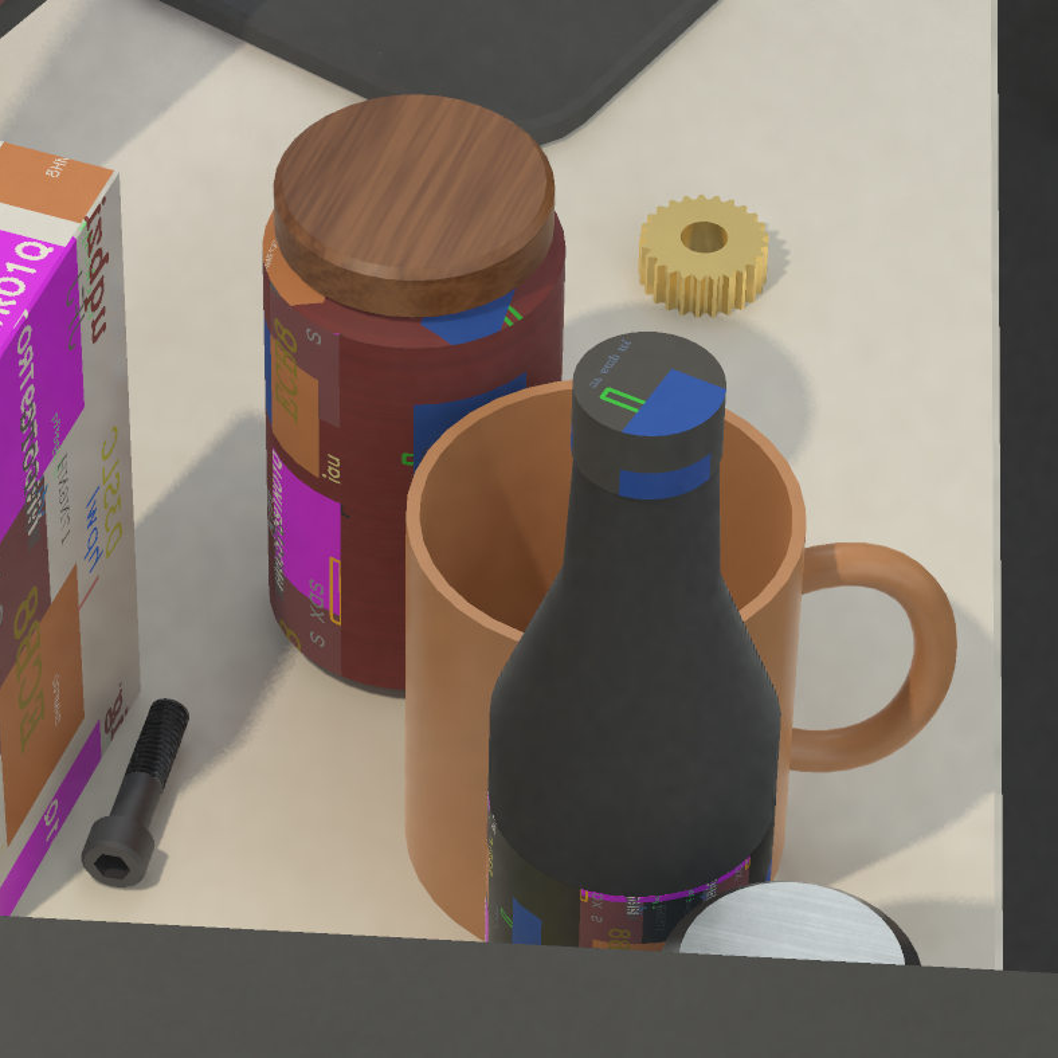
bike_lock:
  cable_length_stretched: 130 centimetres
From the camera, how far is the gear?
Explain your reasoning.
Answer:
Real size ≈ 3.2 cm
Edges: (640, 253), (767, 259)
Size in pixels = √((767 − 640)² + (259 − 253)²) = 127 px
Focal length ≈ 5900 px
Distance = focal length × real size ÷ size in pixels = 5900 × 3.2 ÷ 127 = 148.7 cm
